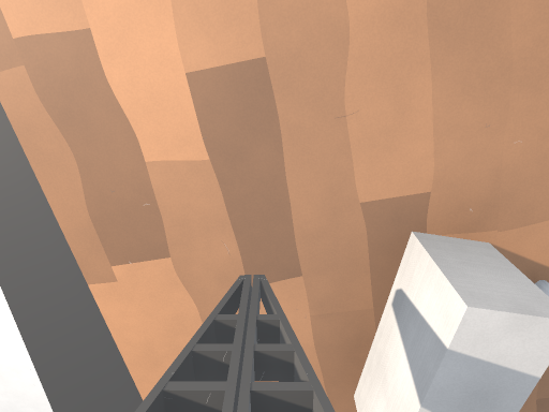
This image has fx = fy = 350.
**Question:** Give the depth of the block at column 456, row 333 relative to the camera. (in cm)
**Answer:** About 12.6 cm.

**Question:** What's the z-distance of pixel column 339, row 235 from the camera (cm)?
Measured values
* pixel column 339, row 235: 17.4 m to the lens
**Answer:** I think there's been a mix-up: it looks like 17.4 cm, not 17.4 m.

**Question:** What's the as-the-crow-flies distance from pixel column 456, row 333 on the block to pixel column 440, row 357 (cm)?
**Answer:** About 1.4 cm.

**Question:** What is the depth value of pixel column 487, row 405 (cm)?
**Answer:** About 14 cm.

